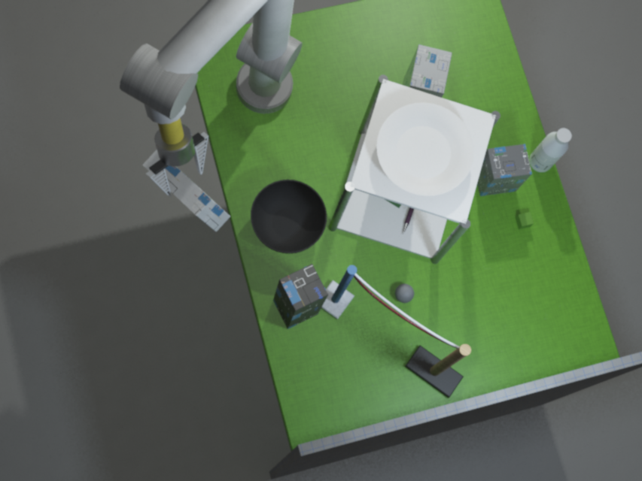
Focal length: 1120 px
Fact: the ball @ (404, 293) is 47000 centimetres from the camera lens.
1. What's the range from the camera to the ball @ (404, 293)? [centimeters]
I think there's been a mix-up: it looks like 225 centimetres, not 47000 centimetres.
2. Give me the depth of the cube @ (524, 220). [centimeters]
The depth is 233 centimetres.
